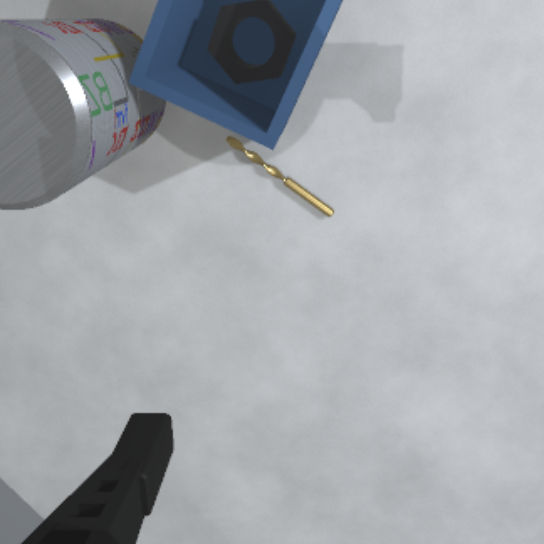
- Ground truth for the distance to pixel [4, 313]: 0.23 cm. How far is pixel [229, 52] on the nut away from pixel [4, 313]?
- 22.5 cm
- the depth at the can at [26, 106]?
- 22.5 cm
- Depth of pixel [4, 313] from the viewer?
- About 39.5 cm, going by the photo. Is 0.23 cm a typo?
